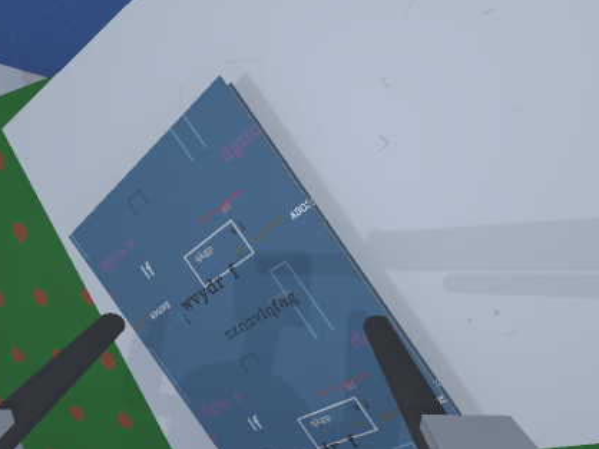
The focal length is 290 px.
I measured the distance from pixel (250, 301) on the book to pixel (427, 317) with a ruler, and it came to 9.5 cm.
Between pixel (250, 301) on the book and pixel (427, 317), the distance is 9.5 cm.
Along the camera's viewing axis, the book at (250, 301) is 16.1 cm out.
